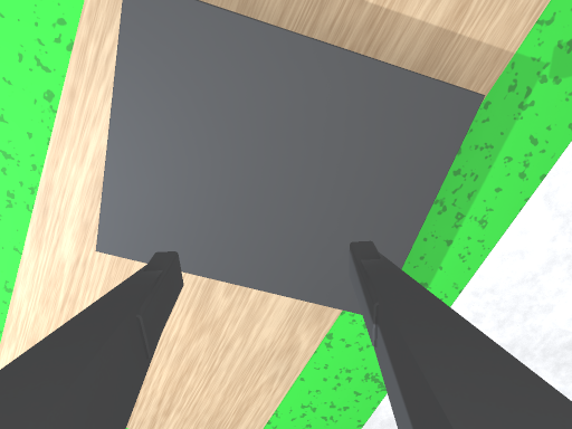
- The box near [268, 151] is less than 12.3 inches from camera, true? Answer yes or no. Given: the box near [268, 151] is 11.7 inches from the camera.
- Yes.
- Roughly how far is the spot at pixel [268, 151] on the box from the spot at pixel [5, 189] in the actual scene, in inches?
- 10.9 inches.
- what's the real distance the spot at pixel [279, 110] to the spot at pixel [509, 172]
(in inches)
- 9.7 inches.
